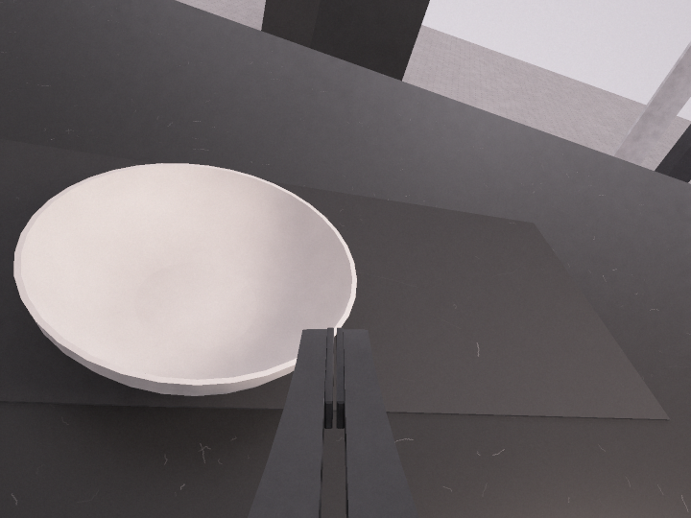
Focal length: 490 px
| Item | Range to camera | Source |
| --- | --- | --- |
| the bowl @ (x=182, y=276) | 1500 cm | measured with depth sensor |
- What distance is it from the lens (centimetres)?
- I think there's been a mix-up: it looks like 33.3 cm, not 1500 cm.
